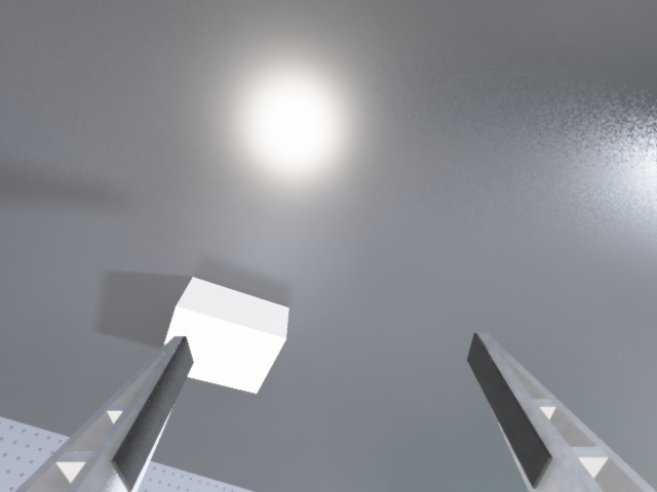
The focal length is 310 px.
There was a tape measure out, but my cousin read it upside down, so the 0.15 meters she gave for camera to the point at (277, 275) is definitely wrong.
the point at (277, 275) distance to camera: 0.19 meters
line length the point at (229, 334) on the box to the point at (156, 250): 0.06 meters
